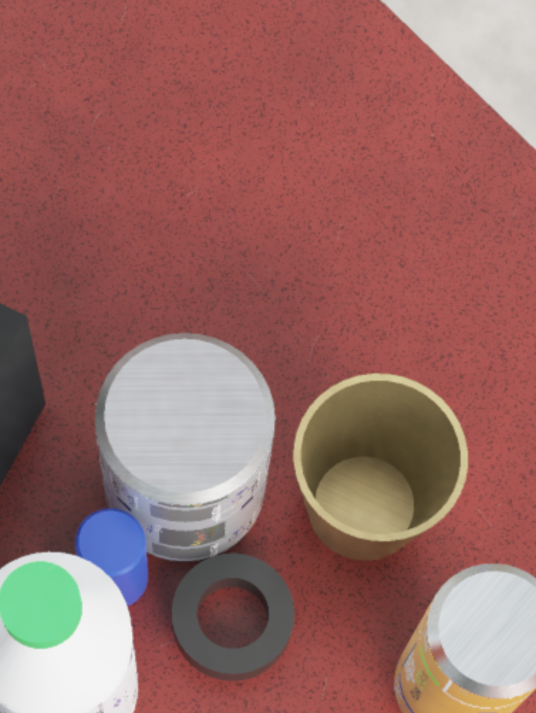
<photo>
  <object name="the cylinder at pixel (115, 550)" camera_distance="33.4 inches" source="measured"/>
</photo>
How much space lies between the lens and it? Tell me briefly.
The answer is 33.4 inches.

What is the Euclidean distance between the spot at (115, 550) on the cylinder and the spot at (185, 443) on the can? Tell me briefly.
I get 2.4 inches.

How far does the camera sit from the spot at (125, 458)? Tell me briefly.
That's 32.2 inches.

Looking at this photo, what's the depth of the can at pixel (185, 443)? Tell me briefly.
The depth is 32.4 inches.

